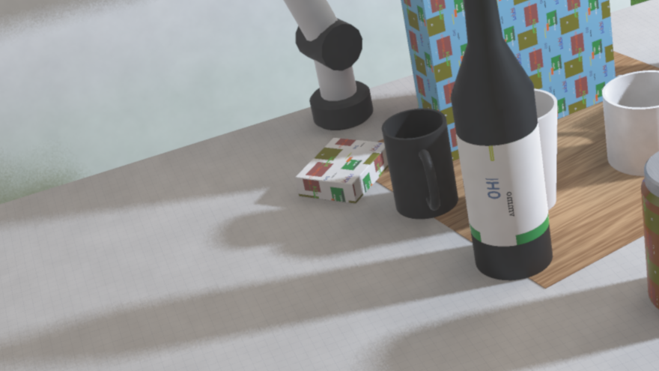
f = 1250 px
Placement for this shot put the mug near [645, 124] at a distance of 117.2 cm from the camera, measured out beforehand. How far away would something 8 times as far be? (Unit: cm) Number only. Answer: 937.6
